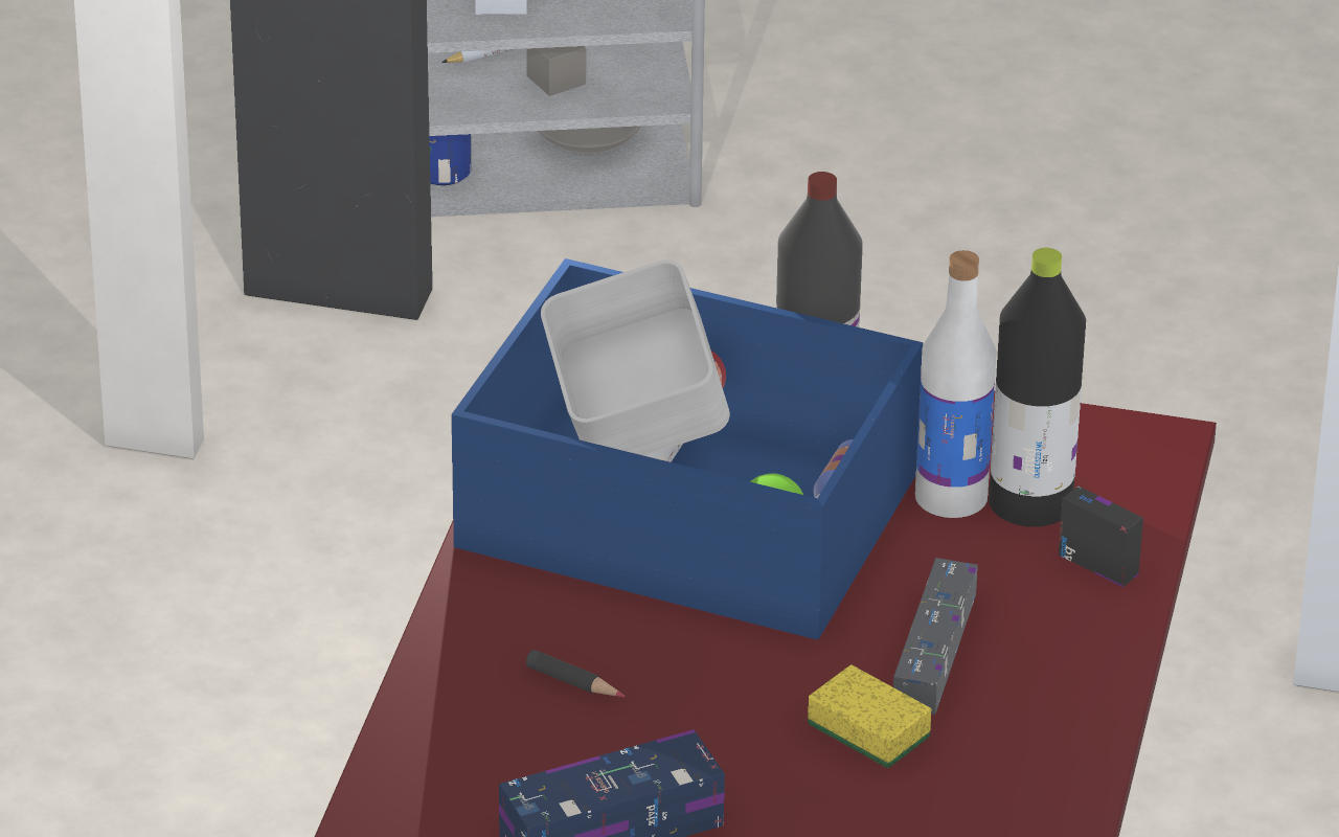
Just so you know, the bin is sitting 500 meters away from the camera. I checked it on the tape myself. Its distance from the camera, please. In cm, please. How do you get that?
500 meters can't be right, so I'll go by the picture.
Real size ≈ 15.9 cm
Endpoints: (561, 387), (707, 340)
Size in pixels = √((707 − 561)² + (387 − 340)²) = 153 px
Focal length ≈ 5050 px
Depth = focal length × real size ÷ size in pixels = 5050 × 15.9 ÷ 153 = 524.8 cm
